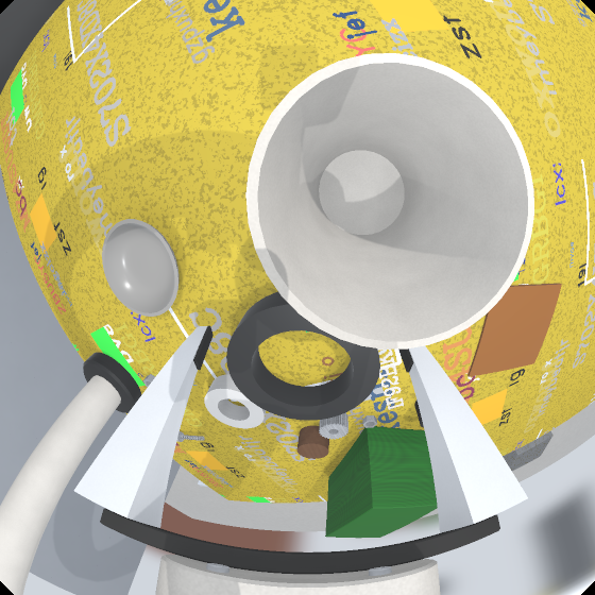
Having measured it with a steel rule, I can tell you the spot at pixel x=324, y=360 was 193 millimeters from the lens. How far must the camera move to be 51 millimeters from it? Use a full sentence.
It works out to 142 millimeters.
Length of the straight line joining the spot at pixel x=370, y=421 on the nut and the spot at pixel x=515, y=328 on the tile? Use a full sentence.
From the spot at pixel x=370, y=421 on the nut to the spot at pixel x=515, y=328 on the tile it is 156 millimeters.
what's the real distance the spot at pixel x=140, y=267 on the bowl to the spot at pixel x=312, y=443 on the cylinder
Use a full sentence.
Measured in 3D, the distance from the spot at pixel x=140, y=267 on the bowl to the spot at pixel x=312, y=443 on the cylinder is 213 millimeters.
